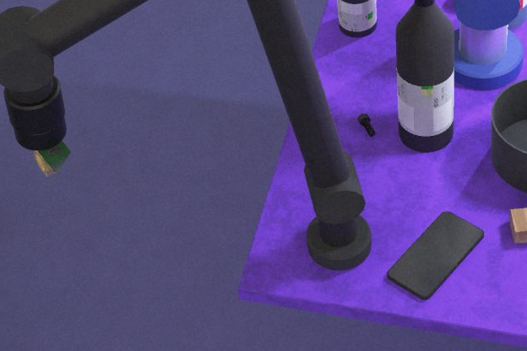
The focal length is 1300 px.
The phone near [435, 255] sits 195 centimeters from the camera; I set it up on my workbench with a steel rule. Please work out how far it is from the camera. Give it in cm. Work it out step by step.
Distance from the camera = 195.0 cm, as given
No estimate is needed, so the answer is 195.0 cm.
